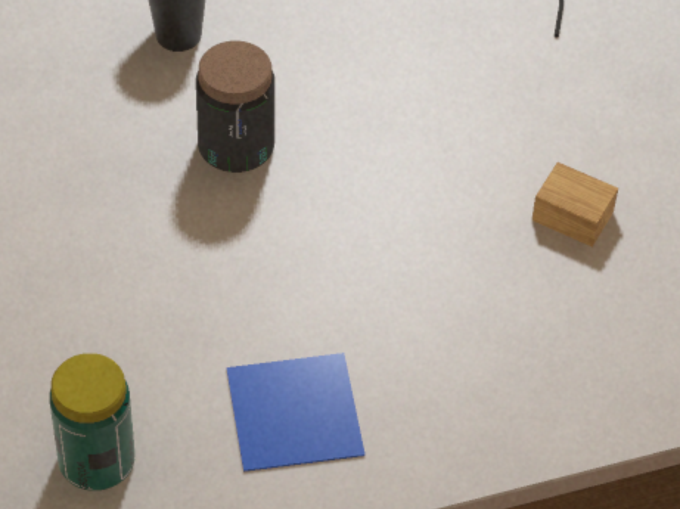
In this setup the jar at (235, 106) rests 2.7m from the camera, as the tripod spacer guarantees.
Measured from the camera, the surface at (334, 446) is 2.6m away.
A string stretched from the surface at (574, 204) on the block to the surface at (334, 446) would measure 0.4m.
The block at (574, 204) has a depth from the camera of 2.7m.
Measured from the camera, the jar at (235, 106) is 2.7m away.
